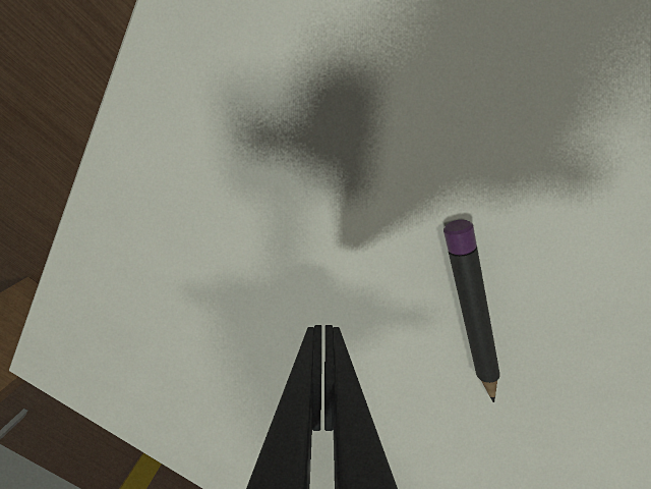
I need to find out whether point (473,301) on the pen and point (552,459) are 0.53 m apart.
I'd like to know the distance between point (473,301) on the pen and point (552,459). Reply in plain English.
0.143 m or so.
